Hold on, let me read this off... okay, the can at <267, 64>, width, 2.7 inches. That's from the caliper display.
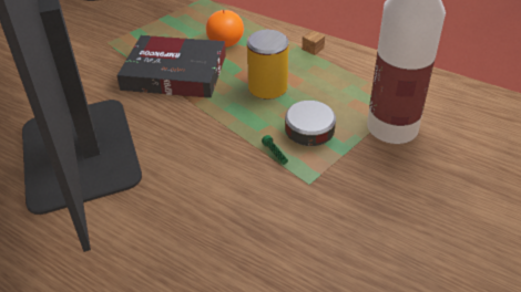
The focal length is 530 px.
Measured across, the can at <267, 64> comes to 2.7 inches.
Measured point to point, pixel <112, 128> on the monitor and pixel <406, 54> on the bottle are 19.1 inches apart.
